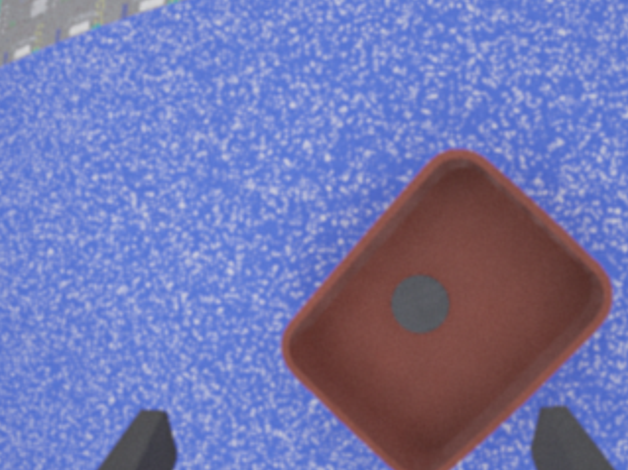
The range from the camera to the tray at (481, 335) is 19.7cm.
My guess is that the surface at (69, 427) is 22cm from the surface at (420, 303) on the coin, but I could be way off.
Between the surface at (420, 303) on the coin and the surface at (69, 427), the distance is 23cm.
